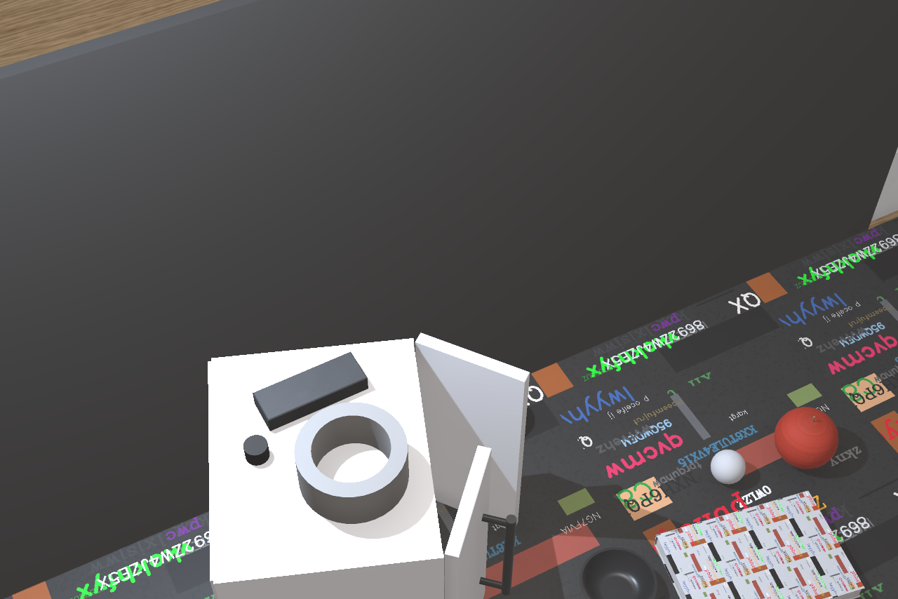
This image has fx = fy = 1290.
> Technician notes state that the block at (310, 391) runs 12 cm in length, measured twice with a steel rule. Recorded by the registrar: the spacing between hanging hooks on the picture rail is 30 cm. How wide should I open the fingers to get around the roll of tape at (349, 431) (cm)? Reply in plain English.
11 cm wide.
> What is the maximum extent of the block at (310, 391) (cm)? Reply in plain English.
It's 12 cm, as stated.
